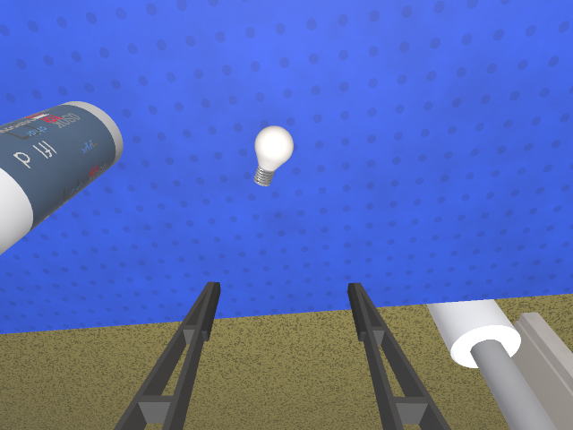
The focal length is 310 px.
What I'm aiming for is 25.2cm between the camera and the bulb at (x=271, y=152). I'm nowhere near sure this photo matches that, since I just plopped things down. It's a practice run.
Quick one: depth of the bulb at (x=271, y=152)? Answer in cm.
26.6cm
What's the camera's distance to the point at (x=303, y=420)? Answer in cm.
230.9cm
